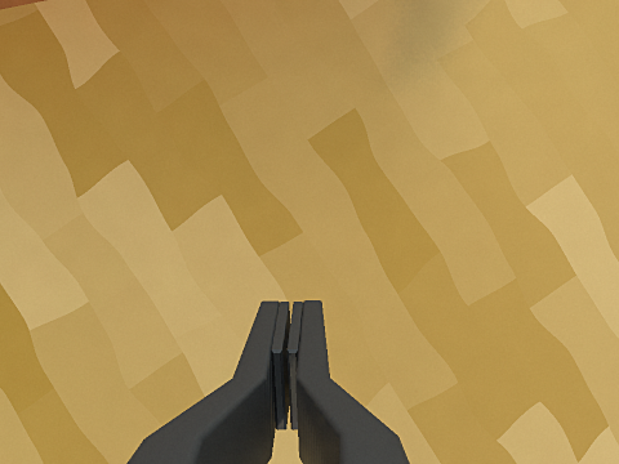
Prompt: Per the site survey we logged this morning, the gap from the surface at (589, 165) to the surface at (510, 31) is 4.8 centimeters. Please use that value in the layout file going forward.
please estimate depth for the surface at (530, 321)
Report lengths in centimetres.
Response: ~16.5 centimeters

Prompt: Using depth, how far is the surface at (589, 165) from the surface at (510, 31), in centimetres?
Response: 4.8 centimeters

